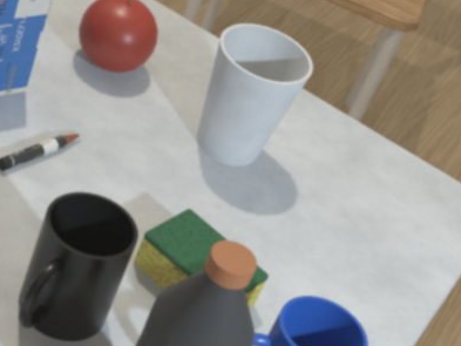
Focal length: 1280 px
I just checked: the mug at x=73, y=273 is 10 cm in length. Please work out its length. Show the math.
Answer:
Physical size = 10.0 cm (given)
No estimate is needed, so the answer is 10.0 cm.
